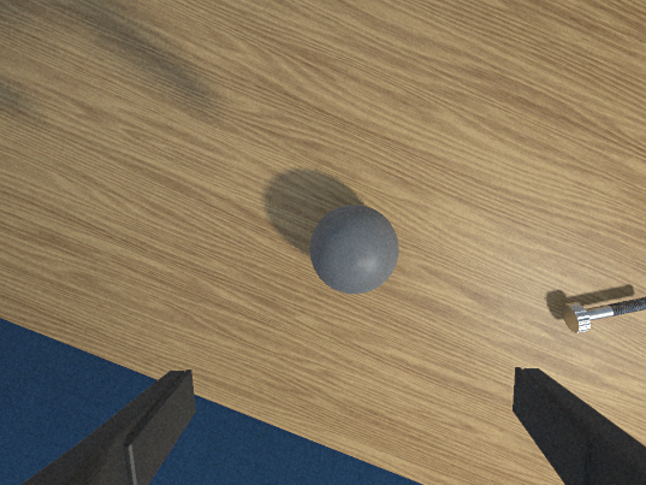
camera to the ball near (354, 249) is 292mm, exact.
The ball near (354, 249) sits 292mm from the camera.
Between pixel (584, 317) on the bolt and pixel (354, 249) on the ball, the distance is 262mm.
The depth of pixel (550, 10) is 306mm.
